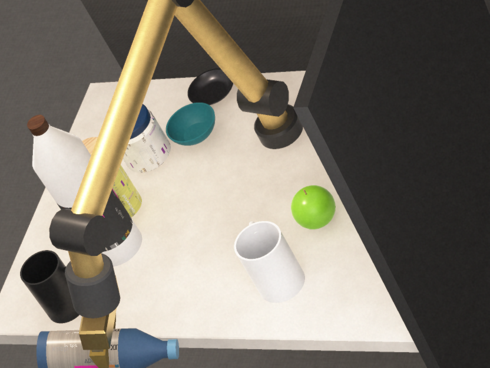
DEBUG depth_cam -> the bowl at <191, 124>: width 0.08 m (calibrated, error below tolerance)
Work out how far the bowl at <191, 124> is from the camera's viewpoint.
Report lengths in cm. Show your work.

Physical size = 8.0 cm (given)
Opposite edges: (167, 136), (214, 113)
Apparent size = sqrt((214 - 167)^2 + (136 - 113)^2) = 52 px
Focal length: about 1820 px
Distance = focal length * physical size / apparent size = 1820 * 8.0 / 52 = 280.0 cm
